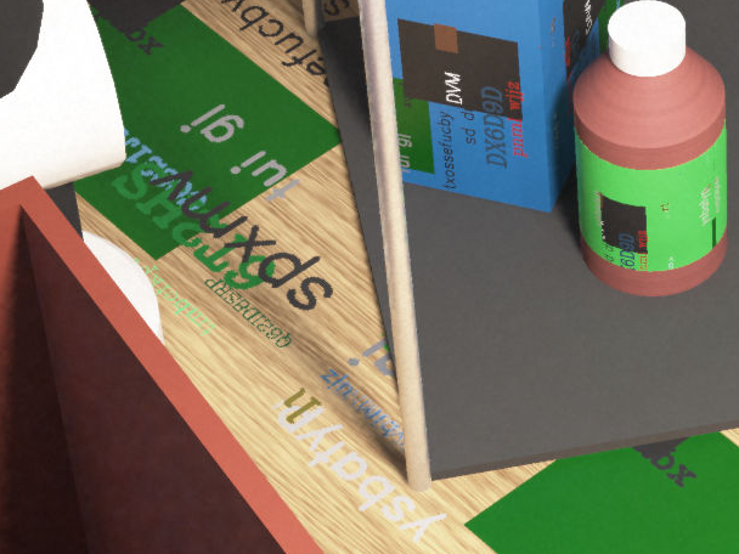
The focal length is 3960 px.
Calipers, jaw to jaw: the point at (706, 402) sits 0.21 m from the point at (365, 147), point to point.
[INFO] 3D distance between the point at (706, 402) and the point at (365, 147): 0.21 m.
